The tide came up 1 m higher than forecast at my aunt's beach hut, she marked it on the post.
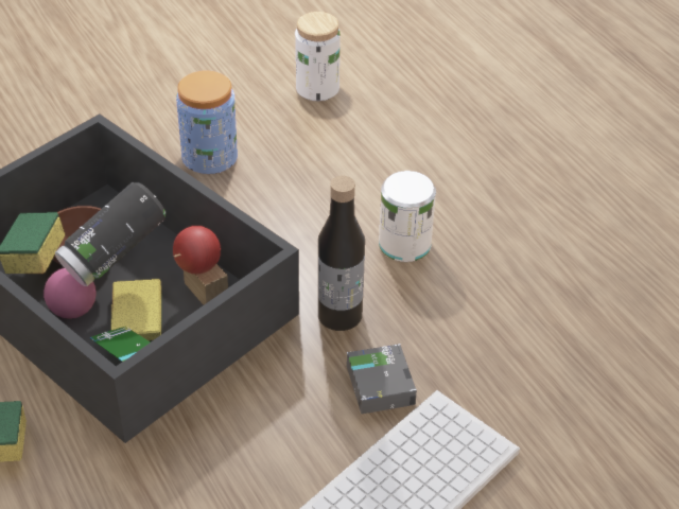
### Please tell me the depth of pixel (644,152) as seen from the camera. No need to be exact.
Its depth is about 1.9 m.

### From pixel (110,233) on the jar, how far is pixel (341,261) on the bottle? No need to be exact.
Around 0.3 m.

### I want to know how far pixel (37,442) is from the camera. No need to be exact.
About 1.5 m.

